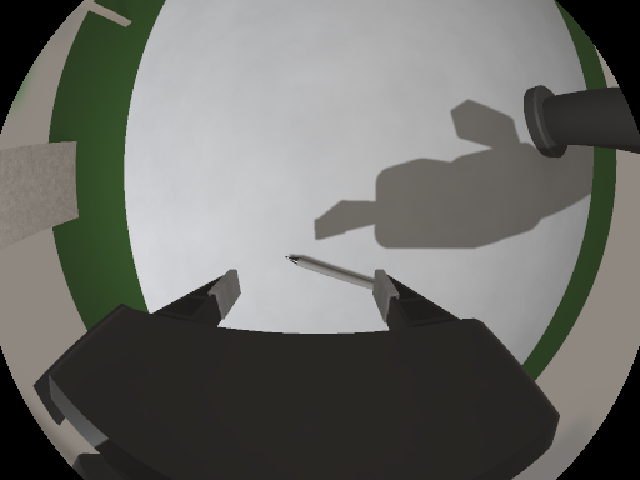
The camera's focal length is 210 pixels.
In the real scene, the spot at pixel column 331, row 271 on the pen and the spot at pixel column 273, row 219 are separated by 6.8 centimetres, point to point.
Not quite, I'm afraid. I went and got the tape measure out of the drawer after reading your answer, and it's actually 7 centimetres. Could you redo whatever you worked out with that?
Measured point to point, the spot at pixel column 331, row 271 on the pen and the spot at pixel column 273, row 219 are 7 centimetres apart.
